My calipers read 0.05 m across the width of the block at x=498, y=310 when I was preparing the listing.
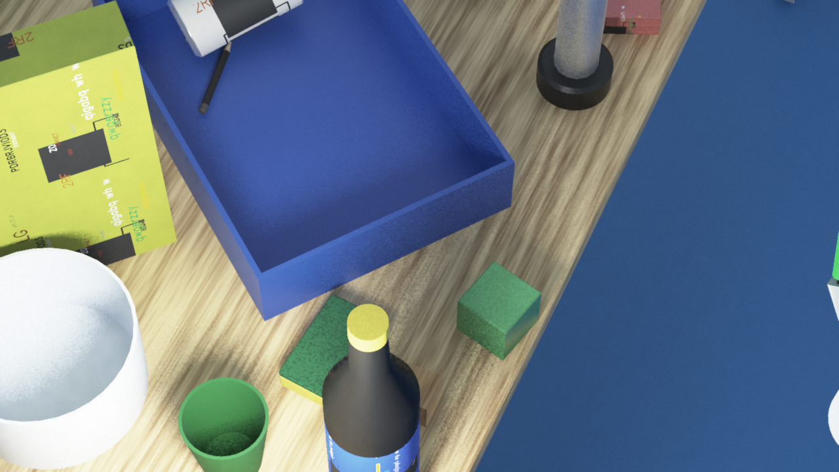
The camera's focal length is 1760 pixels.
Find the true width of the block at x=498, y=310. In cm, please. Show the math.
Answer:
True size ≈ 5.0 cm (given)
Answer: 5.0 cm
